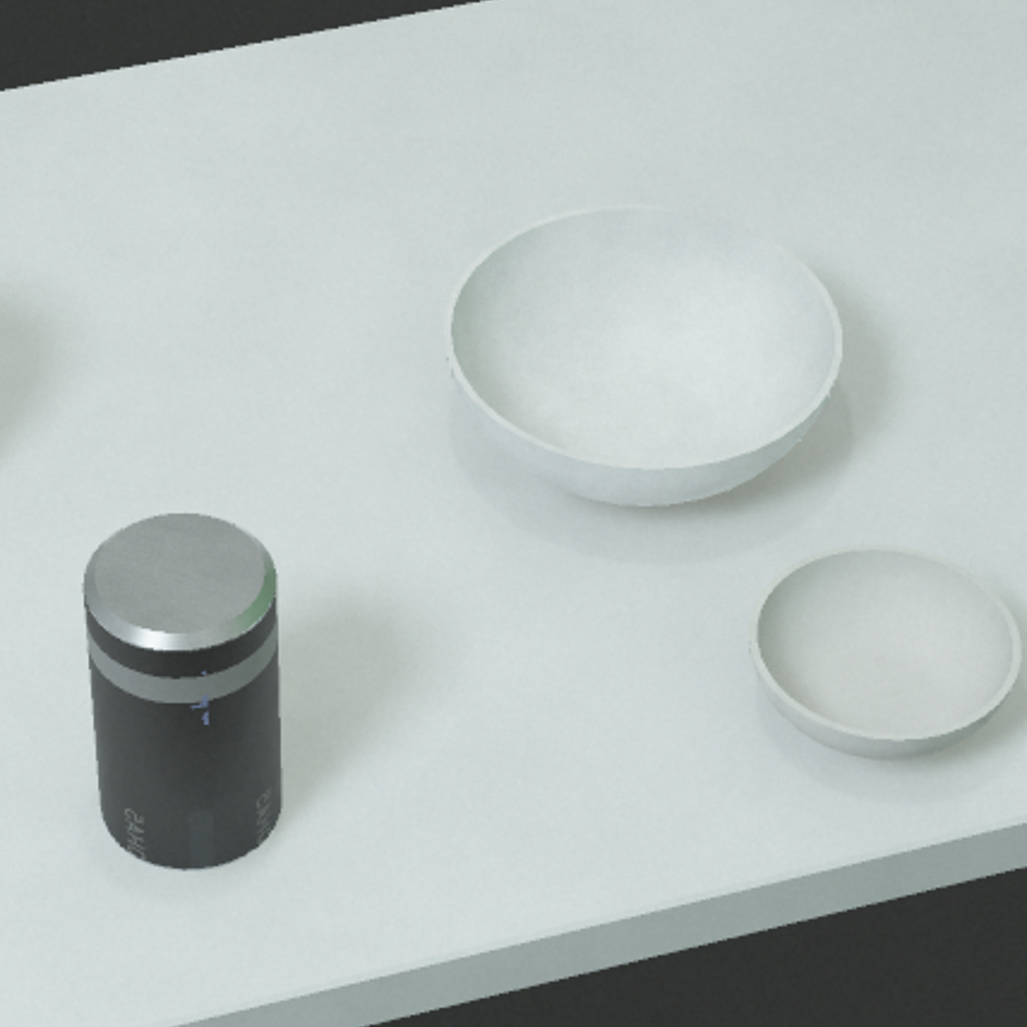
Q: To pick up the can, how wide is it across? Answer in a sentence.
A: The physical width of the can comes out to 0.06 meters.
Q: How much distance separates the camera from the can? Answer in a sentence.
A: Relative to the camera, the can sits at a depth of 1.24 meters.
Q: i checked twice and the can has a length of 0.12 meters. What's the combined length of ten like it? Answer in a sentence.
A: It works out to 1.2 meters.
